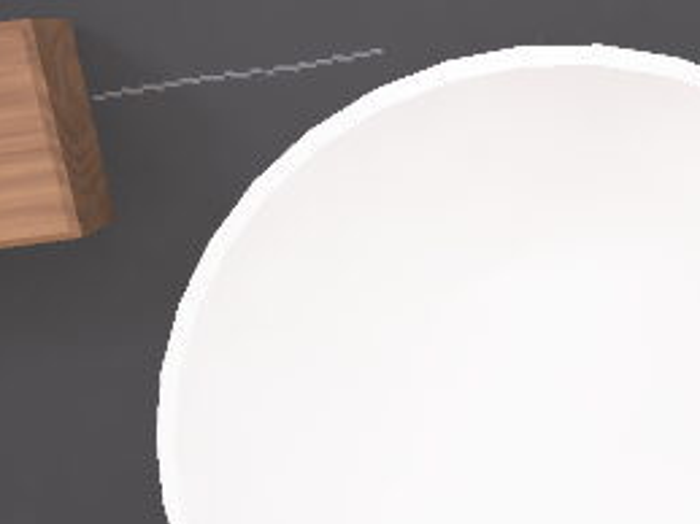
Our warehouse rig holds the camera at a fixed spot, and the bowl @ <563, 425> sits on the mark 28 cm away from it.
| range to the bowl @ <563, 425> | 28 cm |
